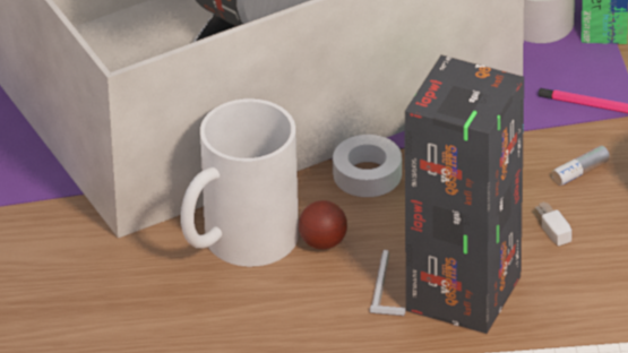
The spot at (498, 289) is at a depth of 3.56m.
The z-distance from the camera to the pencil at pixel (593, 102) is 3.76m.
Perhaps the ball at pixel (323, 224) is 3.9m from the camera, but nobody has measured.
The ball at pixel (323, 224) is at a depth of 3.61m.
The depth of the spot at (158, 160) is 3.62m.
